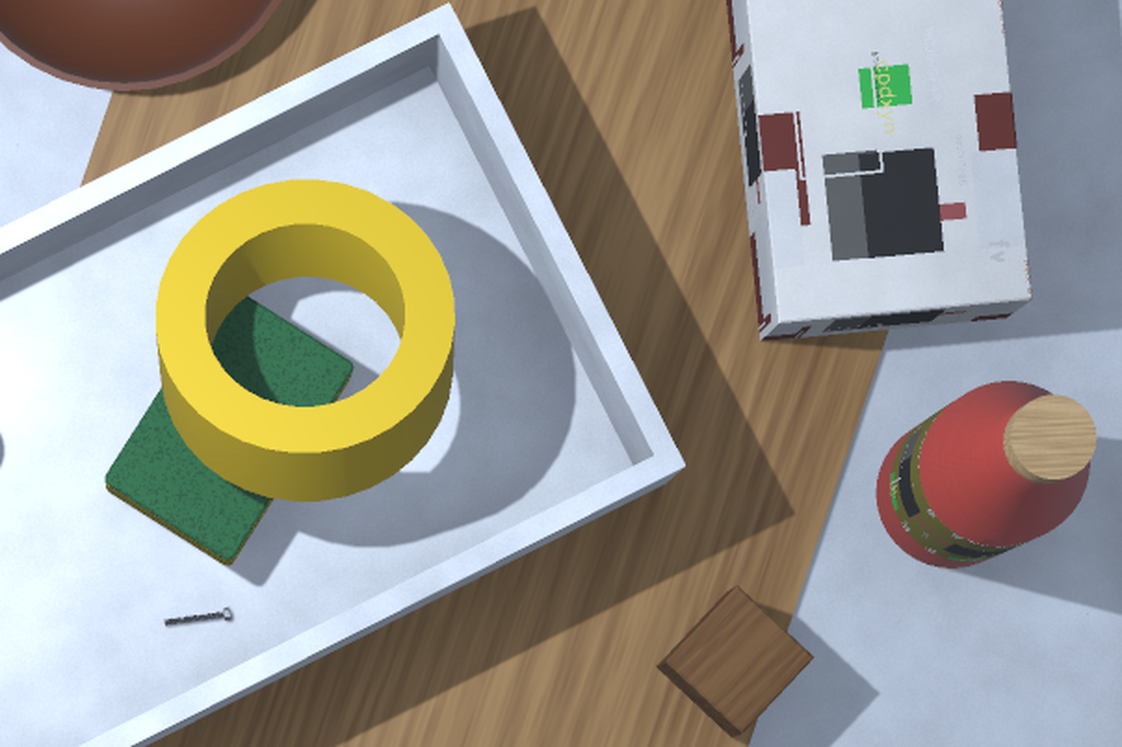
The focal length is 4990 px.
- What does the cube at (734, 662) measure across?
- 0.04 metres
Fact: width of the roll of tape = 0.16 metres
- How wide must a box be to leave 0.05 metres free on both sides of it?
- 0.26 metres
